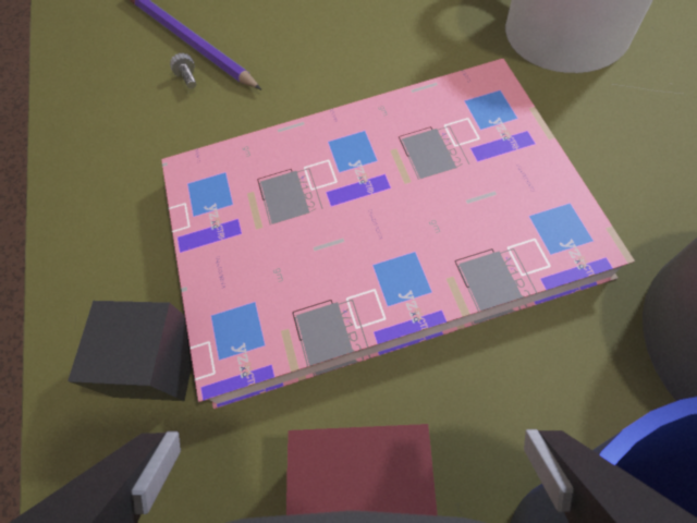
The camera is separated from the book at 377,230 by 22.9 centimeters.
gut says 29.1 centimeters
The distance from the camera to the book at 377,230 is 22.9 centimeters.
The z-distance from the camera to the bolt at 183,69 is 30.3 centimeters.
